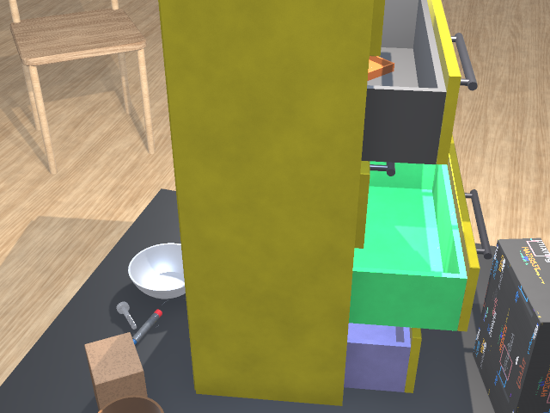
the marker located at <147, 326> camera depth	109.5 cm.
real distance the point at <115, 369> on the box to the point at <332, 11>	51.9 cm.
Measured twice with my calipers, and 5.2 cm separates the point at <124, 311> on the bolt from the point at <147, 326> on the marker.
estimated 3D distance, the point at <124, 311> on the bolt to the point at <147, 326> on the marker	5.2 cm.
